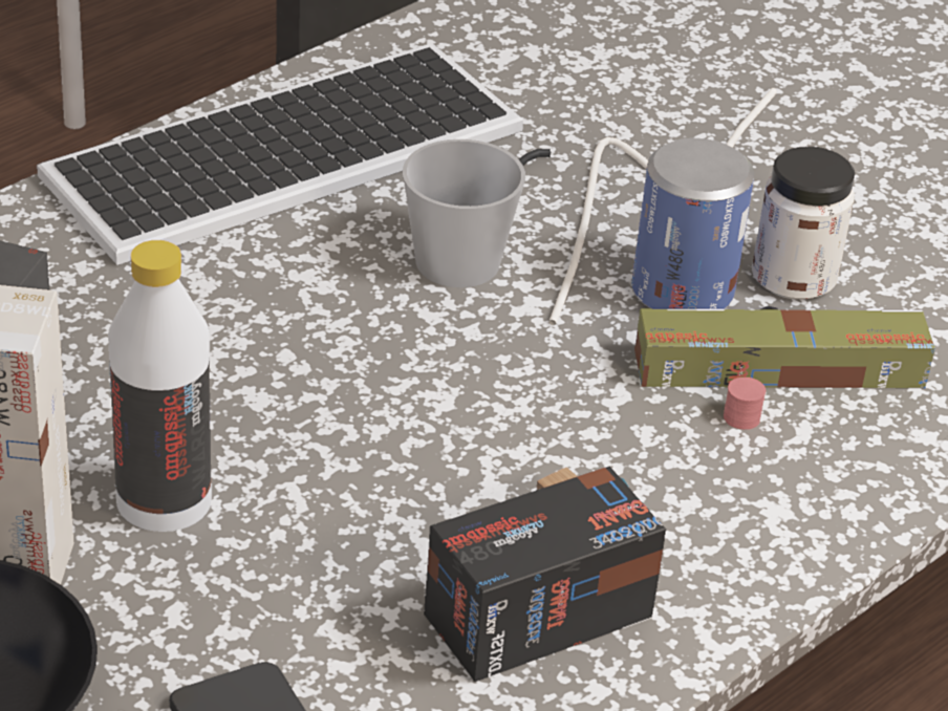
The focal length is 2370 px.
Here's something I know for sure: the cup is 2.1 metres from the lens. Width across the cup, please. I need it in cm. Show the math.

Depth ≈ 210.0 cm (your figure)
Edges: (408, 212), (515, 212)
Span in pixels = 515 - 408 = 107 px
True span = depth * span in pixels / focal length = 210.0 * 107 / 2370 = 9.5 cm
